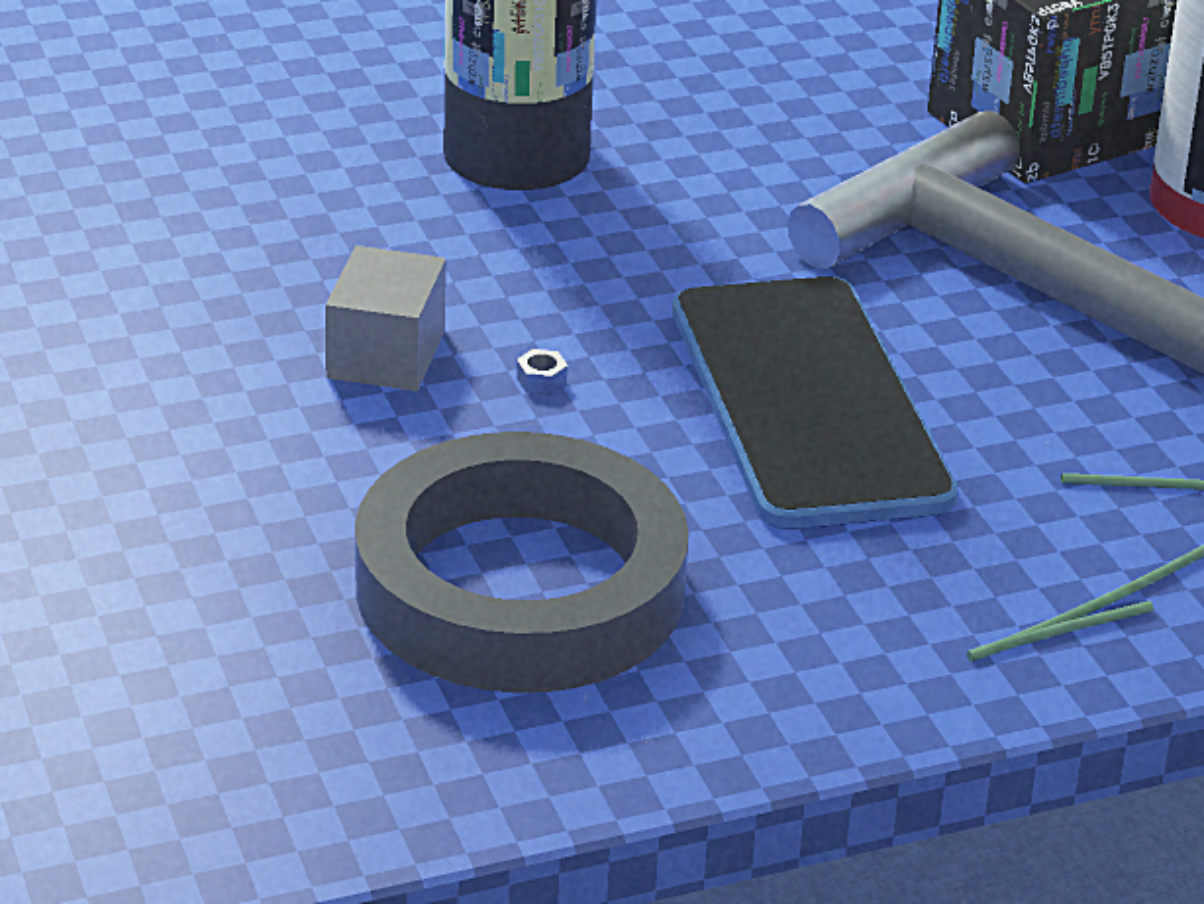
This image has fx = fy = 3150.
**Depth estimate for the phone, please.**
Around 1121 millimeters.

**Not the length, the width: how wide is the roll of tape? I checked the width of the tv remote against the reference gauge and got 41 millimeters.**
Somewhere near 106 millimeters.

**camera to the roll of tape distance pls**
I'd say 984 millimeters.

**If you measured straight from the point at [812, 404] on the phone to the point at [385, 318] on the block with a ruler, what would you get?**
Approximately 155 millimeters.

